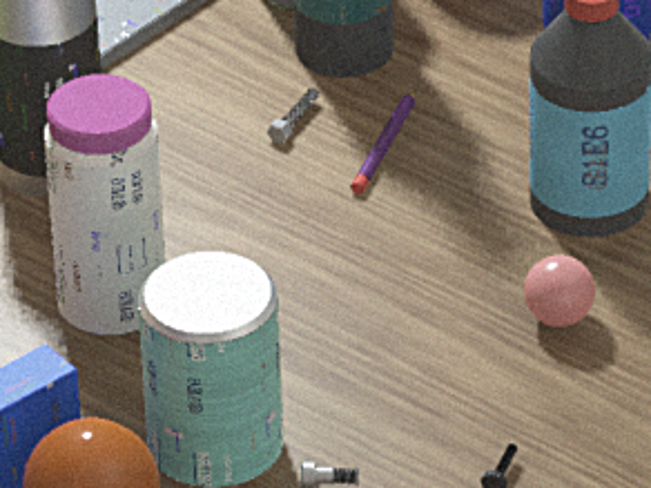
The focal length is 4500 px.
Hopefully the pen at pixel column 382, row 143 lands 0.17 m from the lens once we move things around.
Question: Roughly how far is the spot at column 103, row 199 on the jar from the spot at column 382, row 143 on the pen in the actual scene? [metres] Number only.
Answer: 0.24

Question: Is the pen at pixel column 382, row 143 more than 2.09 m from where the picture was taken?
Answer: Yes.

